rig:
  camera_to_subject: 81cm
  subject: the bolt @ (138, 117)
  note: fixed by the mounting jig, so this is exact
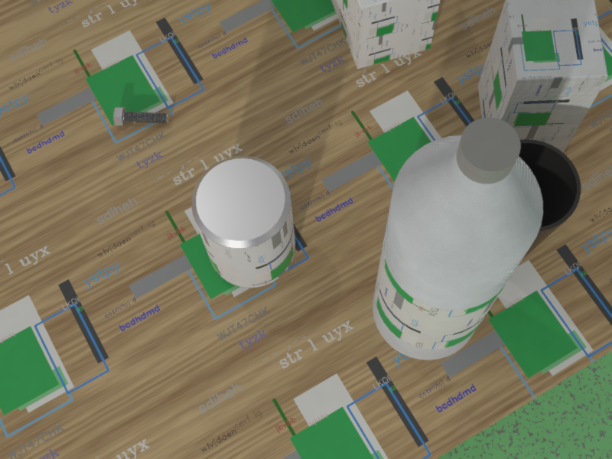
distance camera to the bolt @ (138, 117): 81cm.
